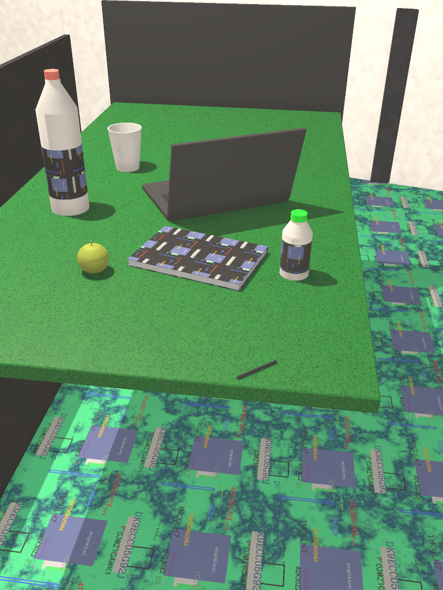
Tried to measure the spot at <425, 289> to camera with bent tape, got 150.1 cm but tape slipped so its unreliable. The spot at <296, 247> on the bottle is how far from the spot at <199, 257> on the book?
about 19.8 cm

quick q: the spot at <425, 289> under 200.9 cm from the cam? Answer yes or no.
no

